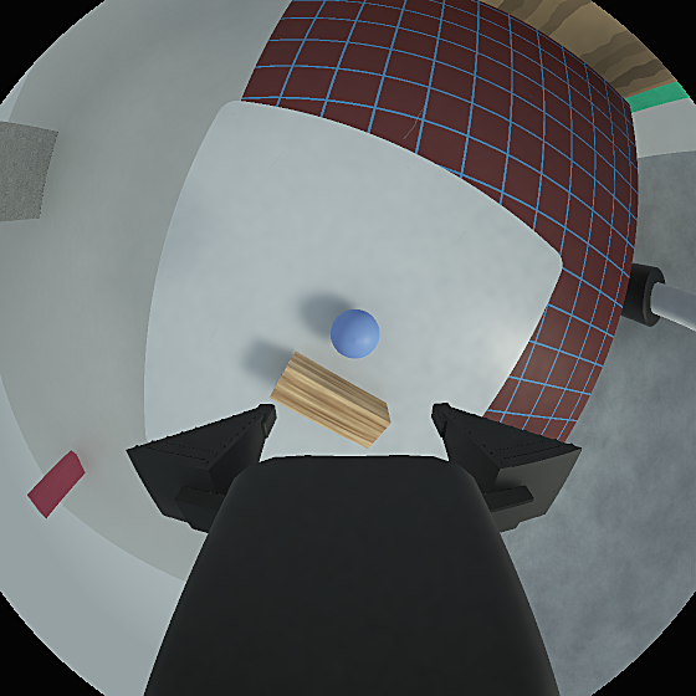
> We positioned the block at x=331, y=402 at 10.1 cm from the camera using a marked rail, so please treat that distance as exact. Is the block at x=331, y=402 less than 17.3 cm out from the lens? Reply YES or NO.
YES
